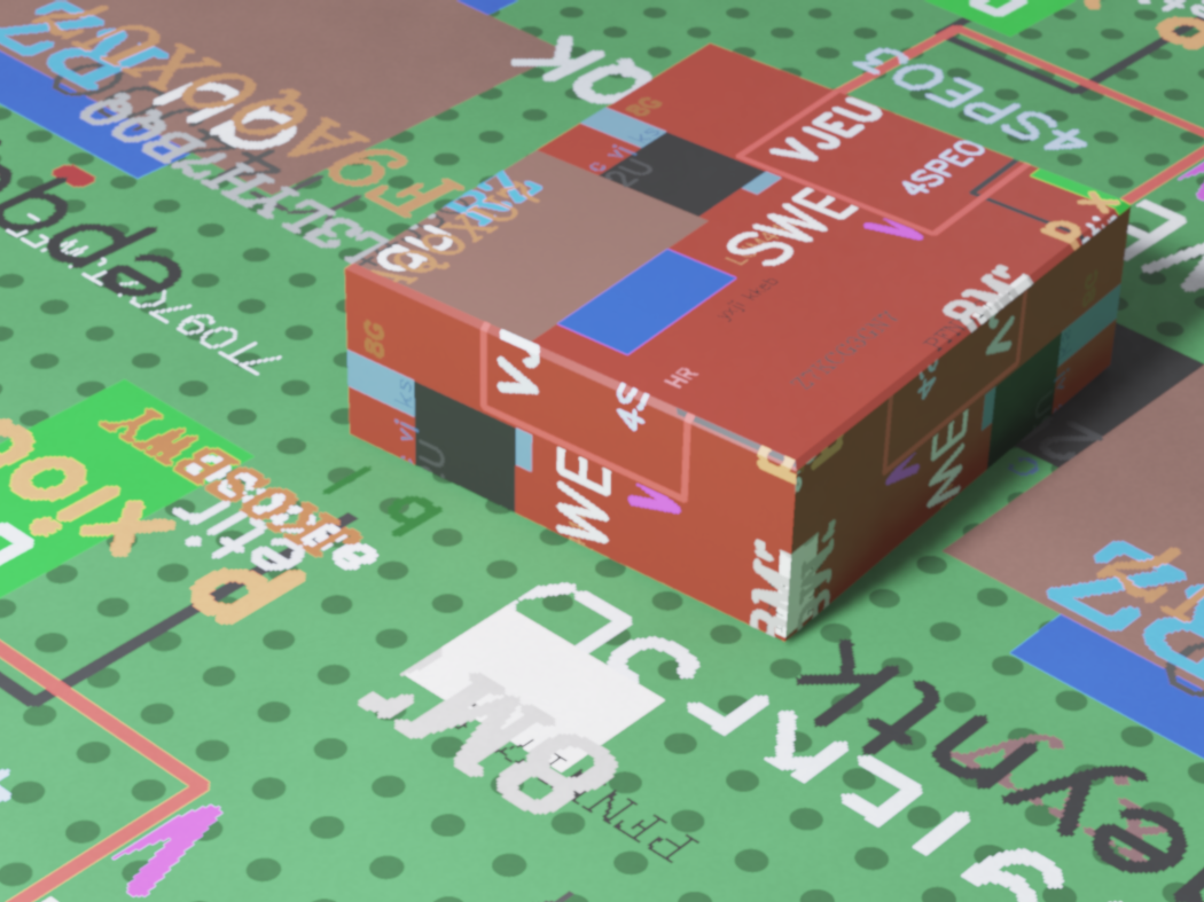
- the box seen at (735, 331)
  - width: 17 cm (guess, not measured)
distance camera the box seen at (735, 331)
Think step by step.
Actual span: about 8.2 cm
Edges: (470, 190), (1010, 448)
Apparent span = sqrt((1010 - 470)^2 + (448 - 190)^2) = 598 px
Focal length: about 3230 px
Depth = focal length * actual span / apparent span = 3230 * 8.2 / 598 = 44.3 cm
